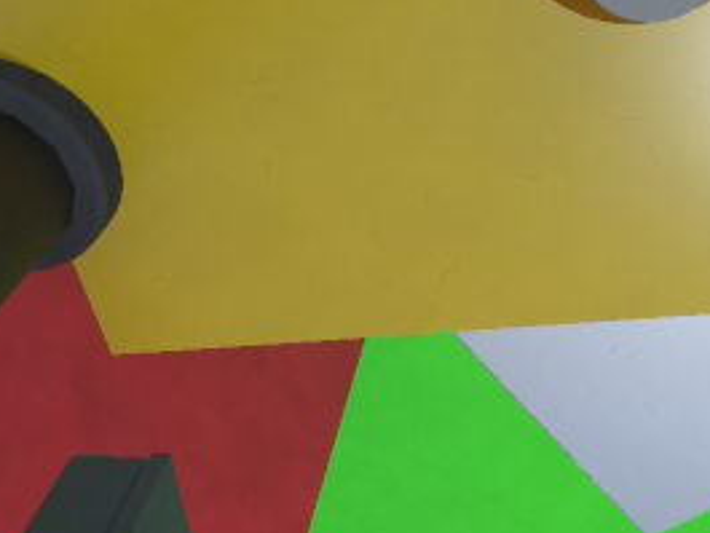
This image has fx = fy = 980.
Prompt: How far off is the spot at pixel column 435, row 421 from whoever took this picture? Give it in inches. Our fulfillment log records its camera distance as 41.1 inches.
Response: 41.1 inches

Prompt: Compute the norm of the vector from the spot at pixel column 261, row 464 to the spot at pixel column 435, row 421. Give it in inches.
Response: 16.5 inches

